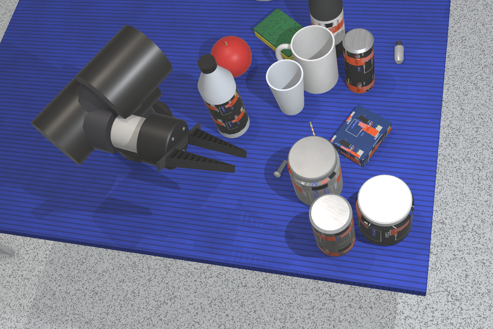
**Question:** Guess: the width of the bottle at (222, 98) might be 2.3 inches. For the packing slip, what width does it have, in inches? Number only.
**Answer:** 2.4

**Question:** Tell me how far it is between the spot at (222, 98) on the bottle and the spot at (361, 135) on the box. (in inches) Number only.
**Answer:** 10

